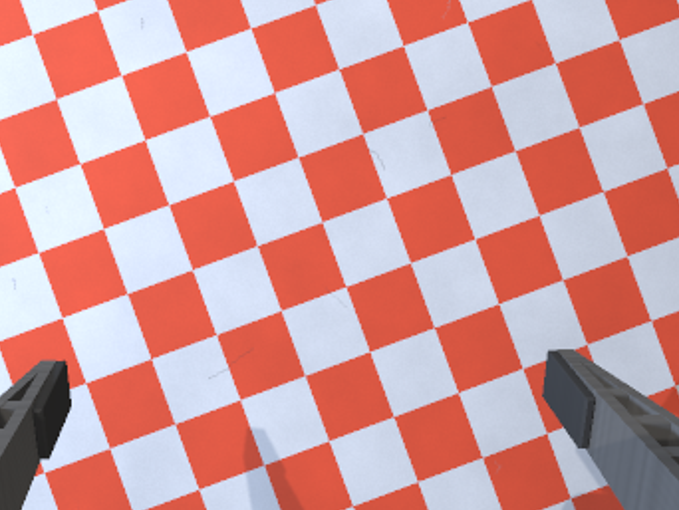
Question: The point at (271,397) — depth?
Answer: 25.6 cm

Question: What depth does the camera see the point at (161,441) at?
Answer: 25.2 cm

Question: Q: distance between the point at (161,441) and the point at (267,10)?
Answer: 16.7 cm

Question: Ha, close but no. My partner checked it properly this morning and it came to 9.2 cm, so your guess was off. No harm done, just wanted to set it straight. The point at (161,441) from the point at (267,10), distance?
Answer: 9.2 cm

